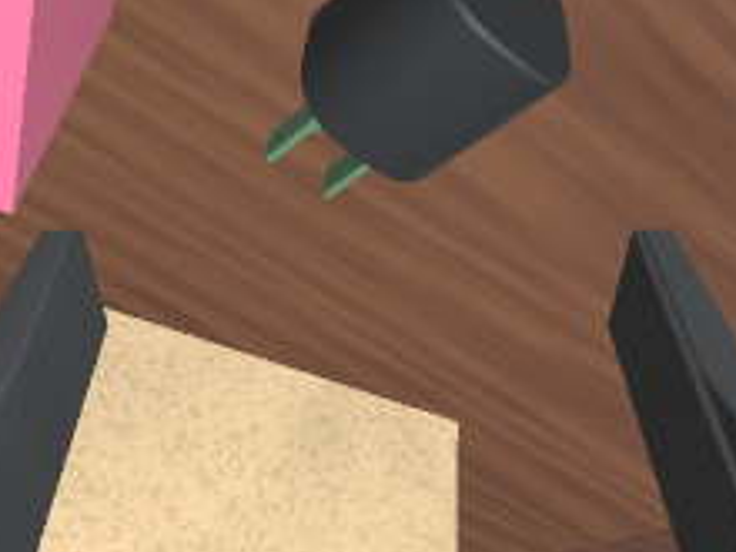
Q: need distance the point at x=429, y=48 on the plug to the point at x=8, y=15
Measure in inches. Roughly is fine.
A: 2 inches
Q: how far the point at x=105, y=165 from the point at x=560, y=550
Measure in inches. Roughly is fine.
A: 10 inches
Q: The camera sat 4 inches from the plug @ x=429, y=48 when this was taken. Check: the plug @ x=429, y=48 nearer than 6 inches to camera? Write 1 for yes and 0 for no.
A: 1
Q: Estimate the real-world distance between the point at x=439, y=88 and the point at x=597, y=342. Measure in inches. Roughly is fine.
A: 5 inches
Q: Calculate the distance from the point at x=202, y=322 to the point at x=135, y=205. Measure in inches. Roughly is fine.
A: 2 inches
